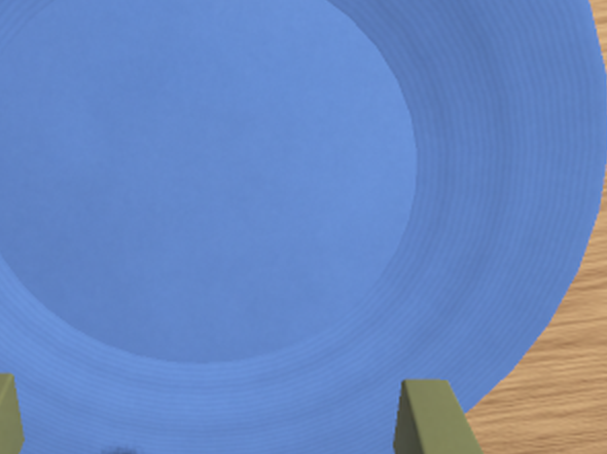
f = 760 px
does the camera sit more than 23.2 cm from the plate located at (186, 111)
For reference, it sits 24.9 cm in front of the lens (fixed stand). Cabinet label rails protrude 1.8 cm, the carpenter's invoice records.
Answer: Yep.
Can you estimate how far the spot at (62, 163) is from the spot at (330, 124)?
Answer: 9.1 cm.
